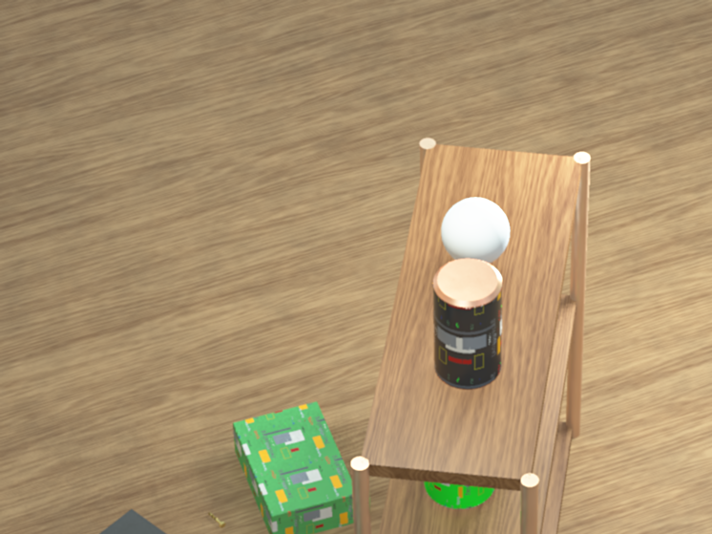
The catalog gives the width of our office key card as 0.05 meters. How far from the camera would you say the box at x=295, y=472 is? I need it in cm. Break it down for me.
Real span ≈ 10.7 cm
Edge pixels: (251, 490), (339, 453)
Span in pixels = √((339 - 251)² + (490 - 453)²) = 95 px
Focal length ≈ 3180 px
Depth = focal length · real span / span in pixels = 3180 · 10.7 / 95 = 358.2 cm
